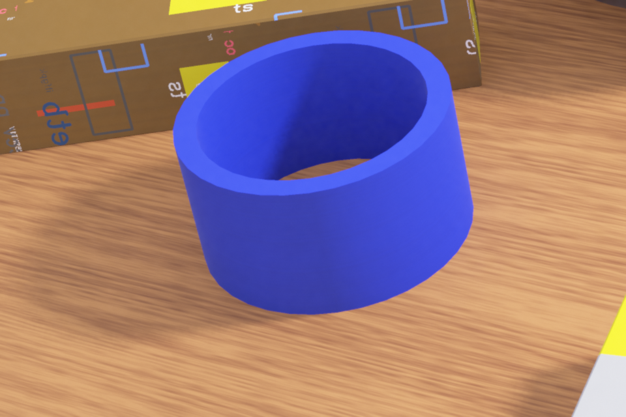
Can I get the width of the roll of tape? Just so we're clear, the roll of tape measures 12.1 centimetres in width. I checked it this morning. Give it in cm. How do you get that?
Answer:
Actual span = 12.1 cm (as stated)
So the width is 12.1 cm.
